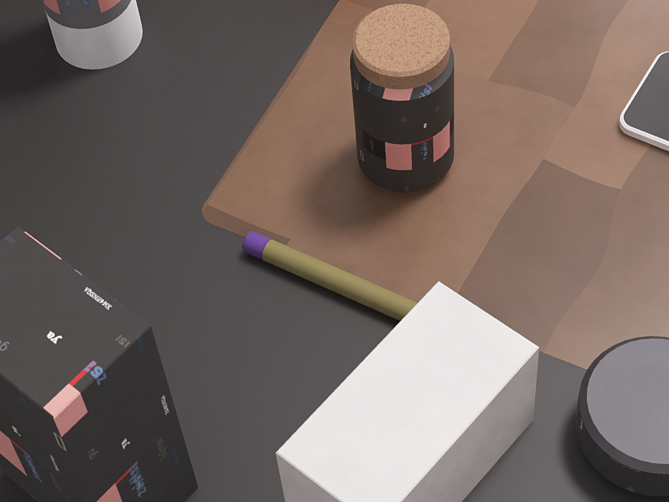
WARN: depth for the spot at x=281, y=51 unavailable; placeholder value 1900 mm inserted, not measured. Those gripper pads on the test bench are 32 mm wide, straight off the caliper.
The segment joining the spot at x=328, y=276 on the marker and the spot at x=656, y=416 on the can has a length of 211 mm.
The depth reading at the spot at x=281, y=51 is 1078 mm.
